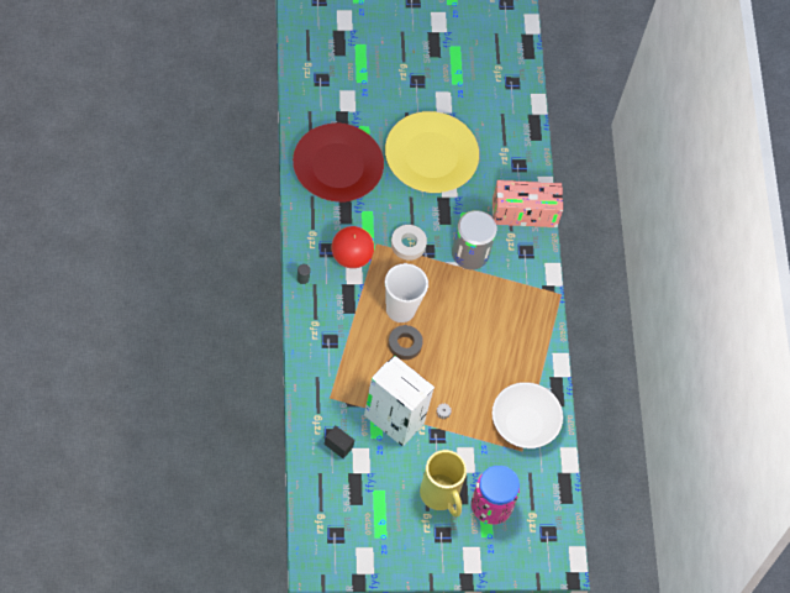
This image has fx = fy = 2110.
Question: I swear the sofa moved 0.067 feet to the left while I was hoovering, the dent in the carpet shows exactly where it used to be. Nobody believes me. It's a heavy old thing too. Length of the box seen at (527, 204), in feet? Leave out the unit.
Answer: 0.4

